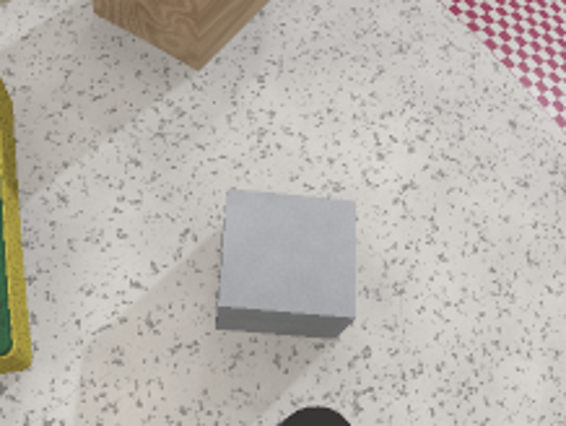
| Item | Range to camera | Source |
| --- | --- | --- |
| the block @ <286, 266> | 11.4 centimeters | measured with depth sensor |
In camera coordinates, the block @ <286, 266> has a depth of 11.4 centimeters.
